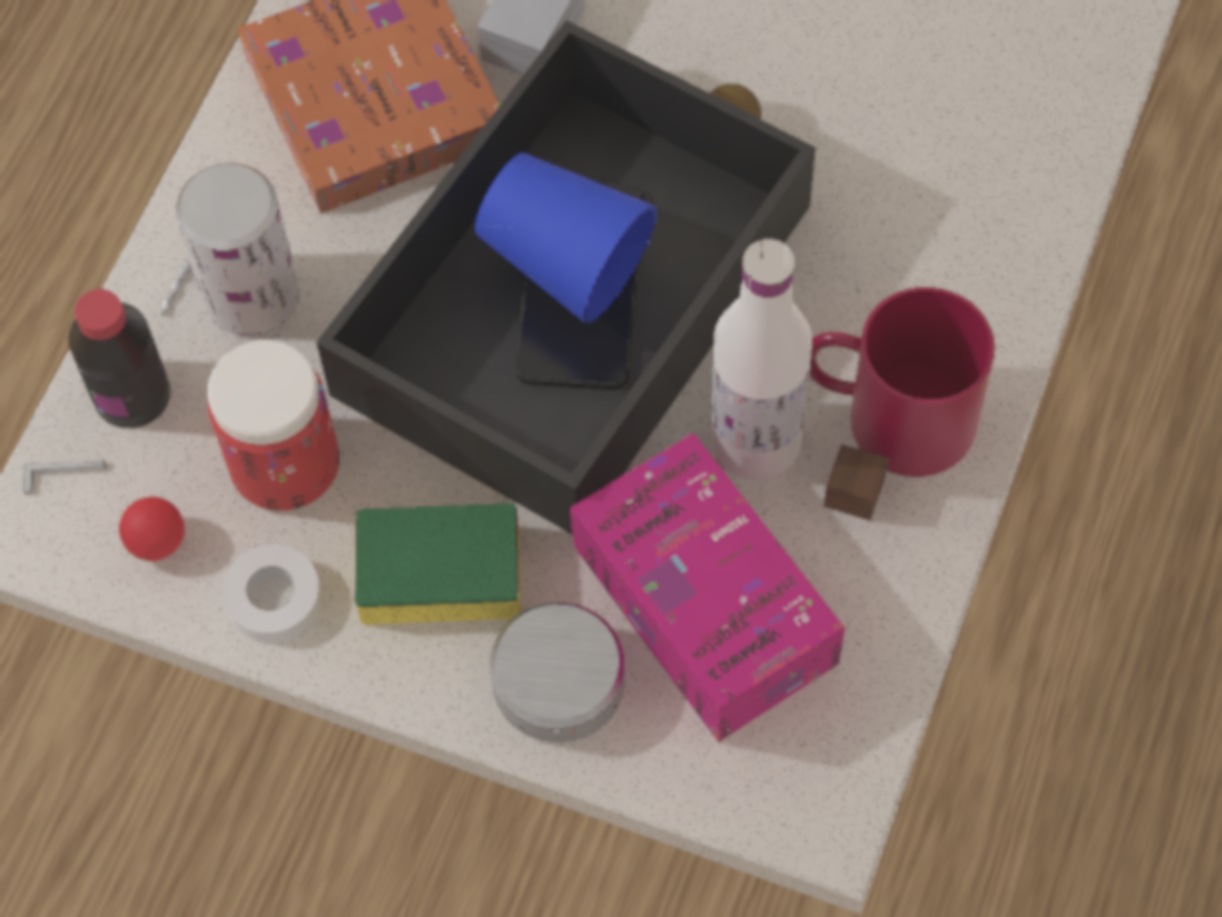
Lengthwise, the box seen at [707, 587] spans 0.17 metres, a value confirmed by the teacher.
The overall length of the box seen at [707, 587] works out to 0.17 metres.
